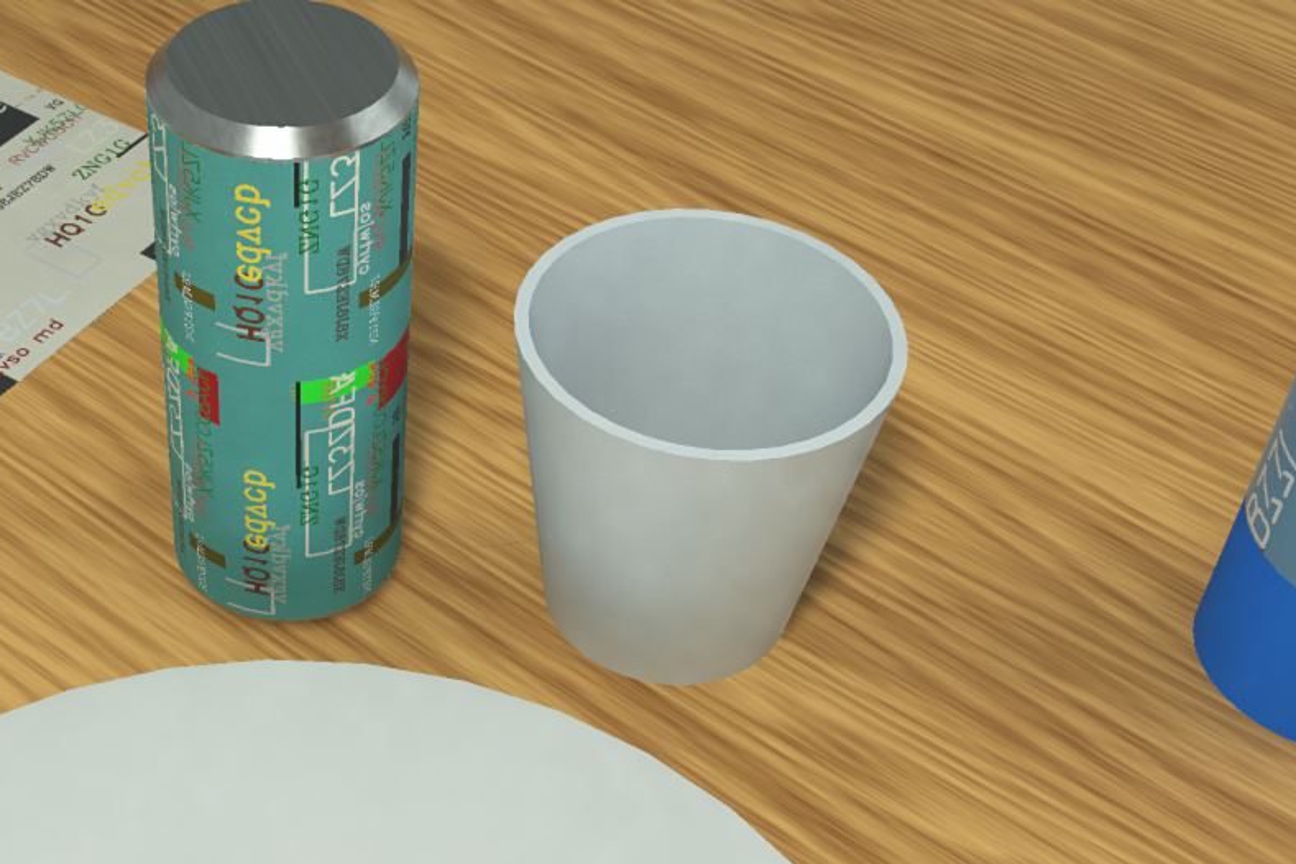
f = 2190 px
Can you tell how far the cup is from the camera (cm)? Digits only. 50.6
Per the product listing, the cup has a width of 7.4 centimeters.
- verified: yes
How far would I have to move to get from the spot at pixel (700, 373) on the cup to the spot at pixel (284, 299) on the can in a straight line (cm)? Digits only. 11.8
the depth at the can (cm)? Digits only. 42.9
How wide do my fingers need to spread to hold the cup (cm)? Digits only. 7.4
